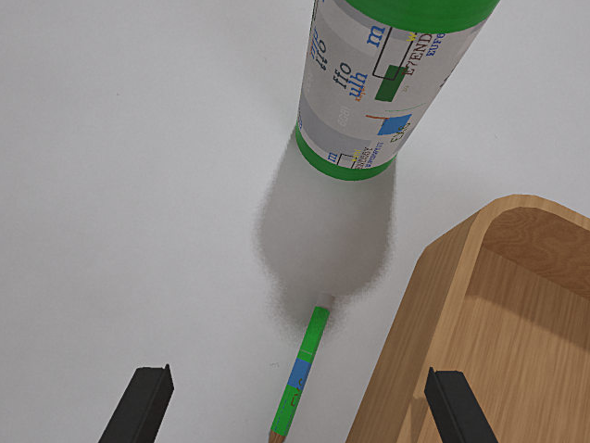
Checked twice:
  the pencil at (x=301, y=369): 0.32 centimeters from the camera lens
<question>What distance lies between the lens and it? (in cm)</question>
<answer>0.32 centimeters can't be right. It looks like about 16.6 centimeters.</answer>
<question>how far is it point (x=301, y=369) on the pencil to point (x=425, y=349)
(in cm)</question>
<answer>6.2 centimeters.</answer>
